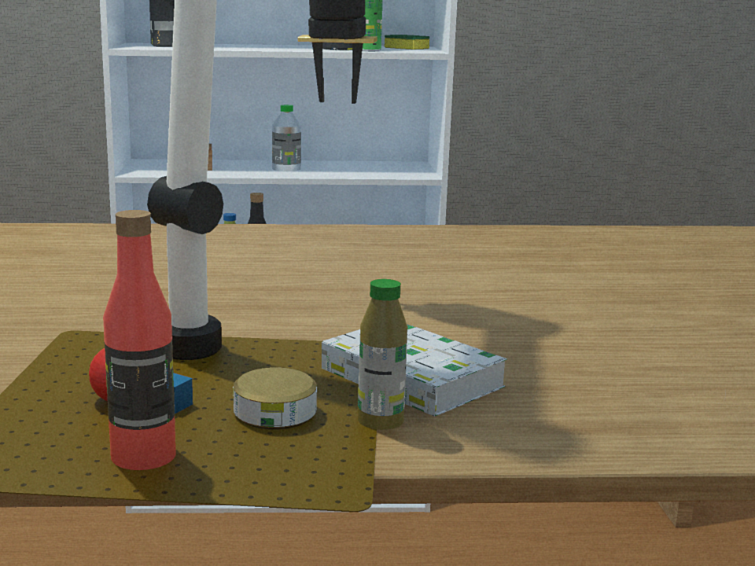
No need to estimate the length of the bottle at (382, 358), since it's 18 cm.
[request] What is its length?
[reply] 18 cm
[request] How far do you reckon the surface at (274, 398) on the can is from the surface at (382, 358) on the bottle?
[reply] 13.4 cm
